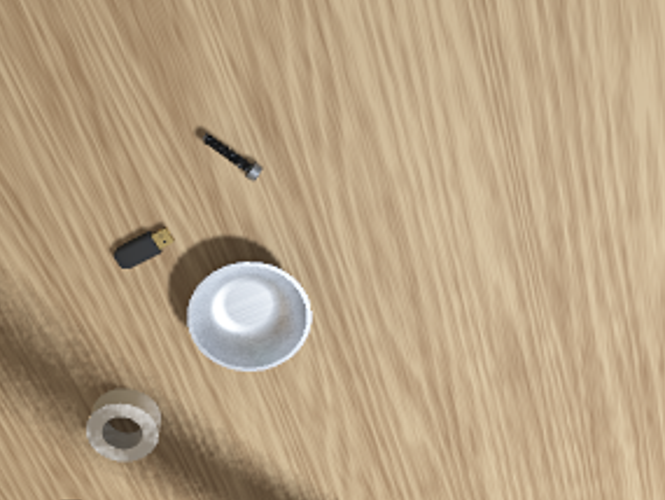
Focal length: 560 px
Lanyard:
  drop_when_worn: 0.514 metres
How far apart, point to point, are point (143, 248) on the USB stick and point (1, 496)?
approx. 0.279 metres
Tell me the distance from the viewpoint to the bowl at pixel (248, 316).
approx. 0.414 metres
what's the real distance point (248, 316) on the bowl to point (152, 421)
approx. 0.114 metres
